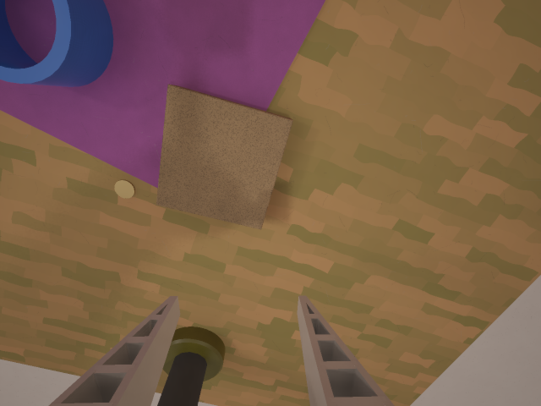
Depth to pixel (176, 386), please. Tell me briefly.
About 11.4in from the camera.

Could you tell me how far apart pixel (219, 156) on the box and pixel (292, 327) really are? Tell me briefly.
Somewhere around 10.3in.

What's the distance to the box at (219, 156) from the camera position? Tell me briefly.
Depth: 8.7in.

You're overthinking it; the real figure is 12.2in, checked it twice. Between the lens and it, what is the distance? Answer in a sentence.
It's 12.2in away.

